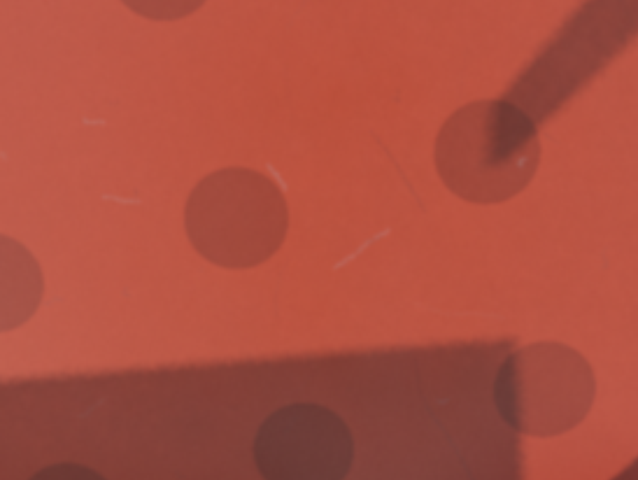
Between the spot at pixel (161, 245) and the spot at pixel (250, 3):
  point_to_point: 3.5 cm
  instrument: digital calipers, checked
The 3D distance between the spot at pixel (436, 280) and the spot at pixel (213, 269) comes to 3.1 cm.
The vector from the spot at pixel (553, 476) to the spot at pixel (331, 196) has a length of 5.2 cm.
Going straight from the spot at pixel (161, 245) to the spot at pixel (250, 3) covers 3.5 cm.
